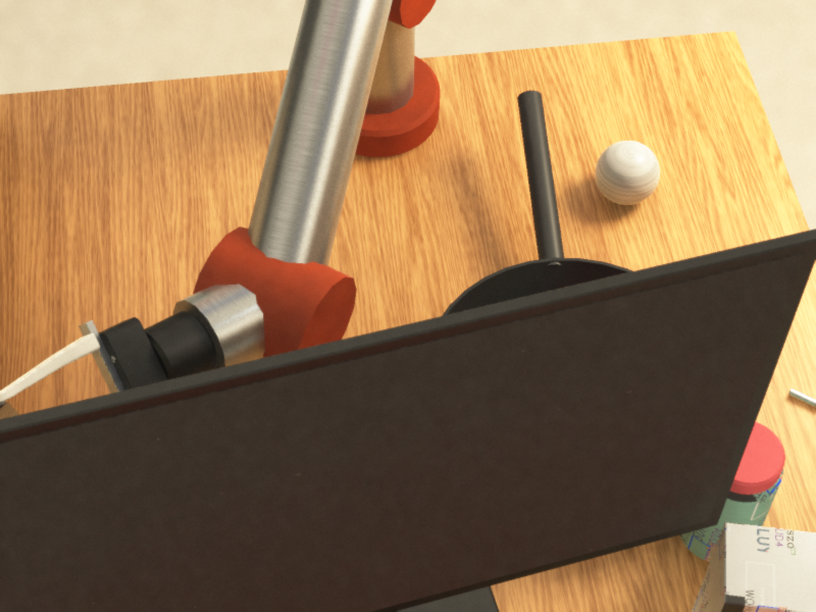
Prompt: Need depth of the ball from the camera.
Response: 1.33 m.

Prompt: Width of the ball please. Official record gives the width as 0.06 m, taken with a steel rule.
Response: 0.06 m.

